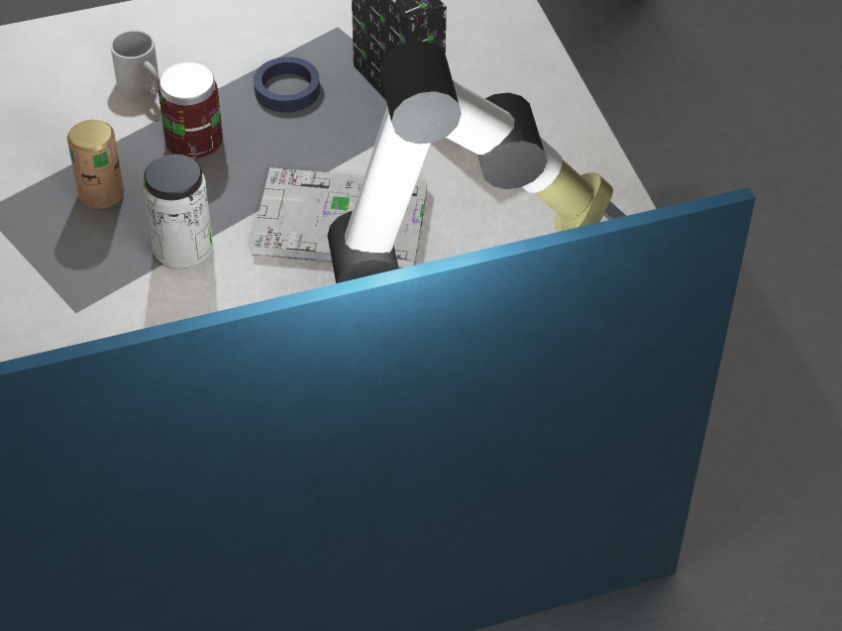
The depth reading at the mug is 2.63 metres.
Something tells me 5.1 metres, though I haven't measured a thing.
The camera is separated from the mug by 2.63 metres.
